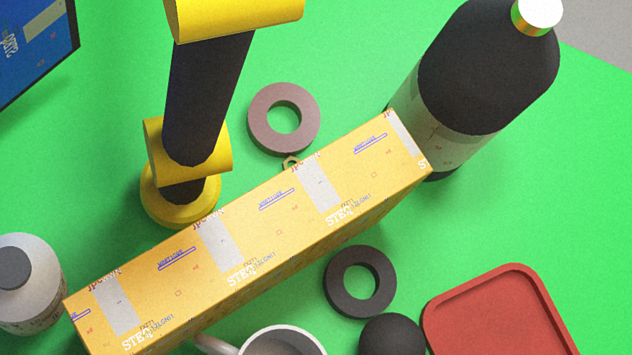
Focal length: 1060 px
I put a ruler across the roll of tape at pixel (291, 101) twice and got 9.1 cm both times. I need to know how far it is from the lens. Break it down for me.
Actual span: about 9.1 cm (as stated)
Opposite edges: (249, 105), (316, 134)
Span in the image = sqrt((316 - 249)^2 + (134 - 105)^2) = 73 px
Distance from the camera = focal length * actual span / span in the image = 1060 * 9.1 / 73 = 132.1 cm
